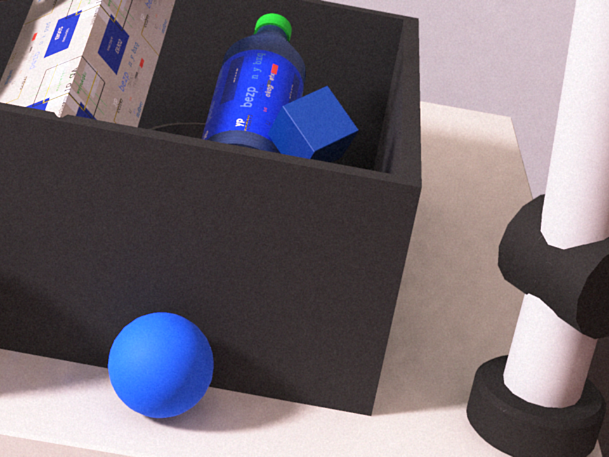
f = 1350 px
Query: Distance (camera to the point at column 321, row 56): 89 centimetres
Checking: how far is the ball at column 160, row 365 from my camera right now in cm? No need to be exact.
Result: 61
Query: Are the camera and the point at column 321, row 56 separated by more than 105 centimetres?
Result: No.
